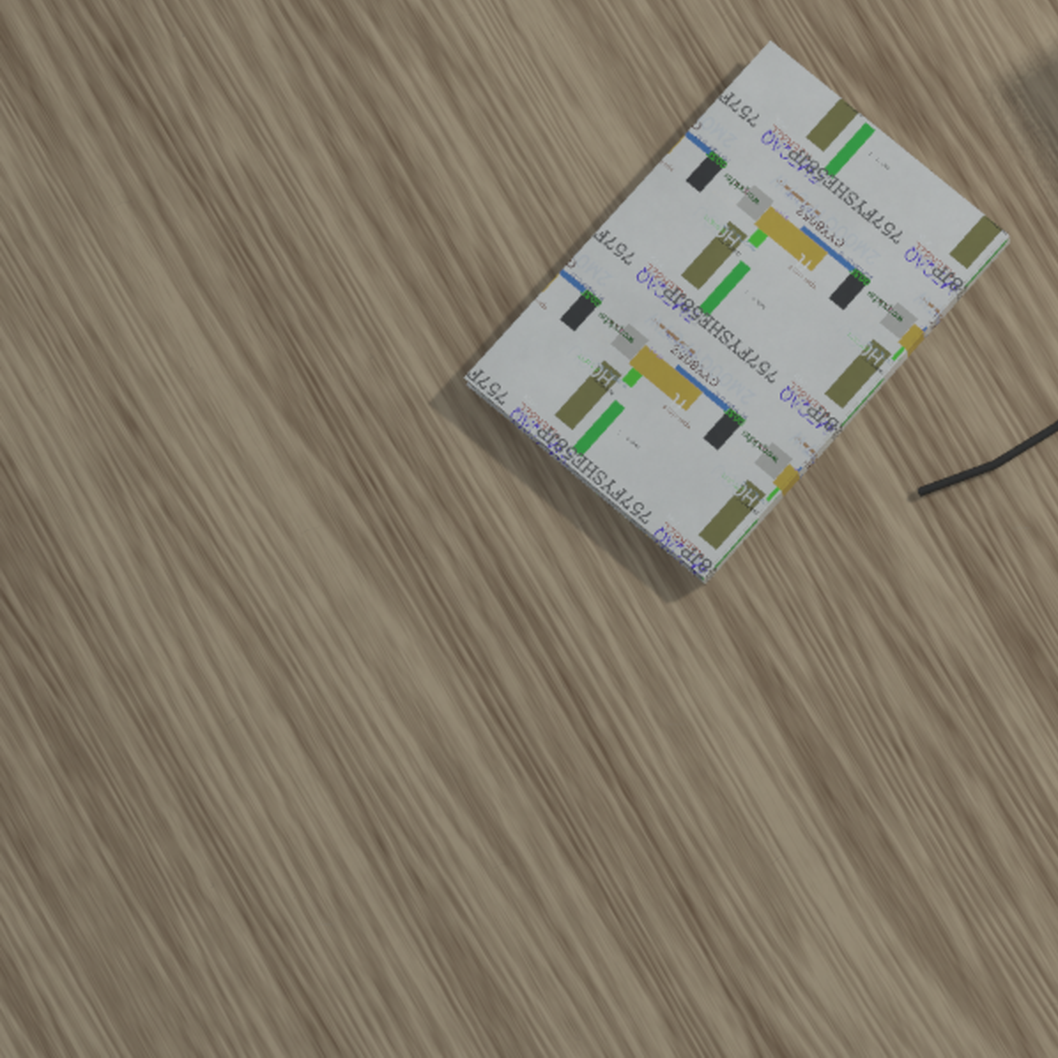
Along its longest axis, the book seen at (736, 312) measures 22cm.
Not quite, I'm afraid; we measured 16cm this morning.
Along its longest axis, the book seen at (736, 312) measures 16cm.
